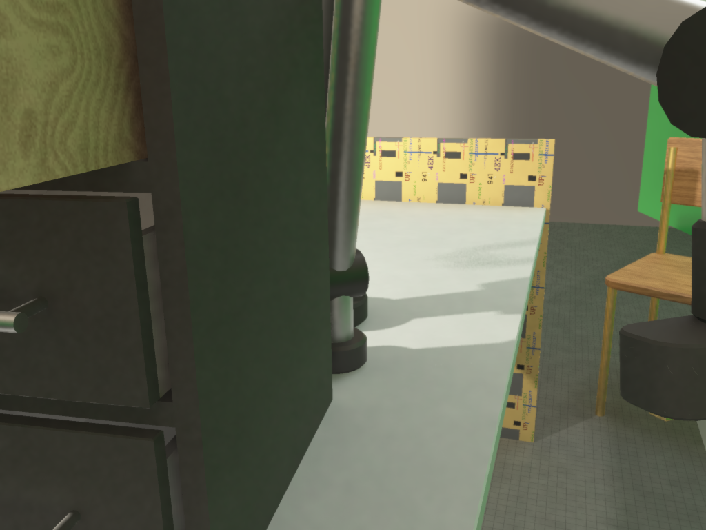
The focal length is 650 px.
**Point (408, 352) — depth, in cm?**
83.2 cm

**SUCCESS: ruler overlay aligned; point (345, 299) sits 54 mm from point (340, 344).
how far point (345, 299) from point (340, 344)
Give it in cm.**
5.4 cm

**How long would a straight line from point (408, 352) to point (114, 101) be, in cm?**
57.5 cm

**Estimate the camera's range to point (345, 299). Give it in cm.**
76.7 cm

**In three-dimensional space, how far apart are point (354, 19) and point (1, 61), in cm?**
42.3 cm

